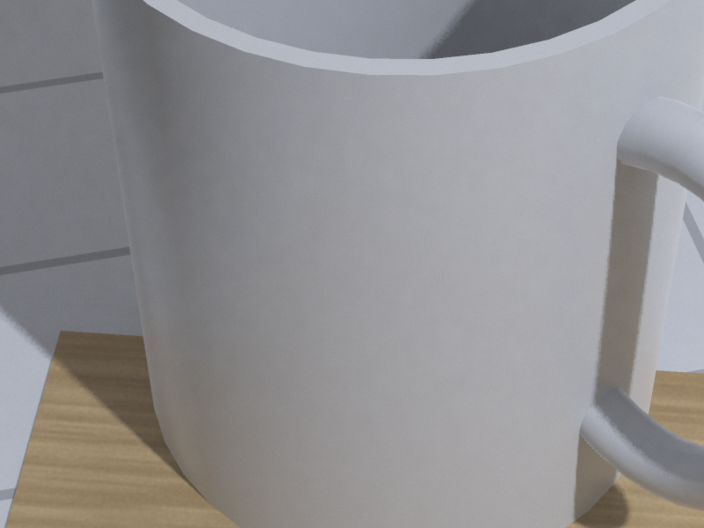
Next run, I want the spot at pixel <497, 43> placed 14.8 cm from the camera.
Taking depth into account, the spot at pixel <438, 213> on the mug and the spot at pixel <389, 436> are 4.8 cm apart.
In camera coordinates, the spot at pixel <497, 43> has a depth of 32 cm.
